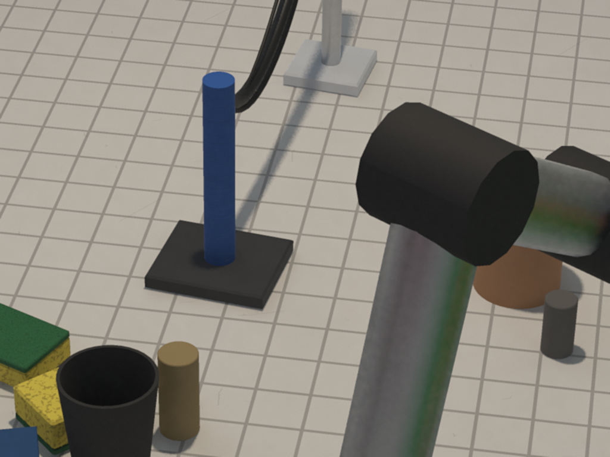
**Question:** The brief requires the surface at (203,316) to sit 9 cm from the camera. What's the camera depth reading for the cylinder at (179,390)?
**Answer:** I'd say 187 cm.

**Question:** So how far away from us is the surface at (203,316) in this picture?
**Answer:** Around 205 cm.

